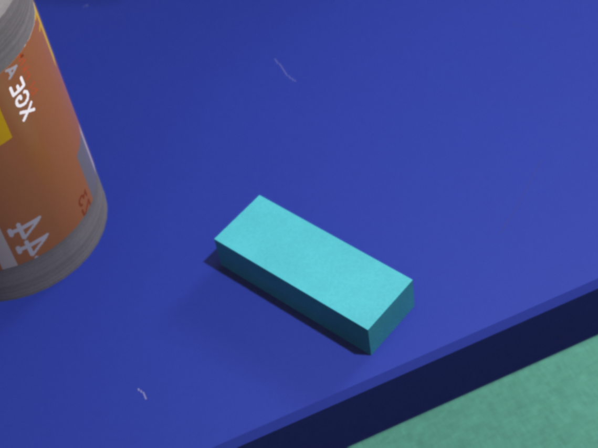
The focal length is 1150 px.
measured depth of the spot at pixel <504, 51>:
16.1 in
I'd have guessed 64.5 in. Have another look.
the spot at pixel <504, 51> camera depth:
16.1 in
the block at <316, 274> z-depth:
13.3 in
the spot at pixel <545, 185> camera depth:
14.4 in
